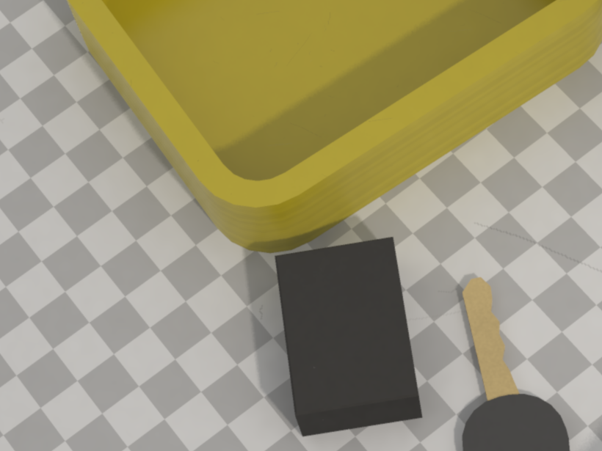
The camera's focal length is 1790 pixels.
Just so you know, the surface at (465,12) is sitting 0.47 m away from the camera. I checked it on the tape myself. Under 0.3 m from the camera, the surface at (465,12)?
No

